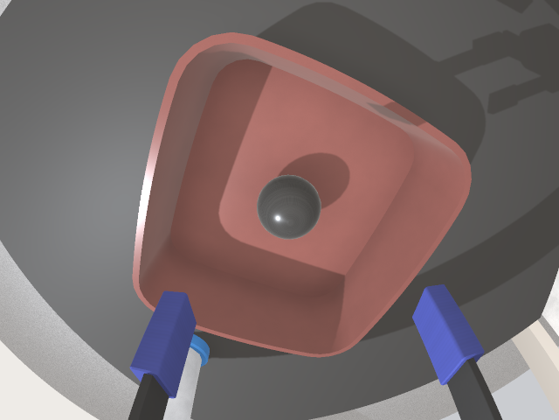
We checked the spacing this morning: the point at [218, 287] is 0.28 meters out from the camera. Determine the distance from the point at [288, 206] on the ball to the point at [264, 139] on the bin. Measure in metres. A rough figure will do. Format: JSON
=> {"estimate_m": 0.07}
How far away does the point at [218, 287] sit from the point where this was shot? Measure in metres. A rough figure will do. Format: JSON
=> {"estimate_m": 0.28}
